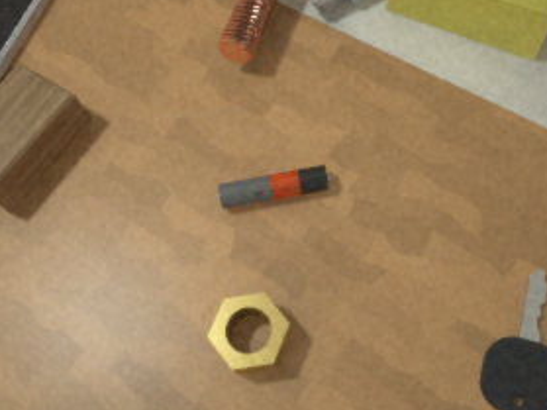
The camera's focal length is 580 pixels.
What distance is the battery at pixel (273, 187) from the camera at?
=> about 23 cm
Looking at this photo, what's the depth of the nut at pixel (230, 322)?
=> about 21.1 cm
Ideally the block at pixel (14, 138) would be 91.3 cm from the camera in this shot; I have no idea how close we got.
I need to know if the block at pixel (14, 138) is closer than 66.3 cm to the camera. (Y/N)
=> Y
